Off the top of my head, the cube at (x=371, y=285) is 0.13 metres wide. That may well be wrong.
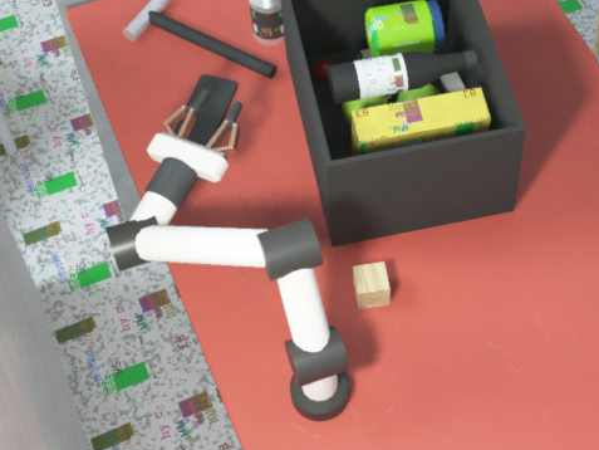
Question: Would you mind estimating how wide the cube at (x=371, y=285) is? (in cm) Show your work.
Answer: Depth ≈ 188.7 cm
Opposite edges: (356, 287), (388, 282)
Size in the image = √((388 − 356)² + (287 − 282)²) = 32 px
Focal length ≈ 1250 px
Real size = depth × size in the image / focal length = 188.7 × 32 / 1250 = 4.8 cm
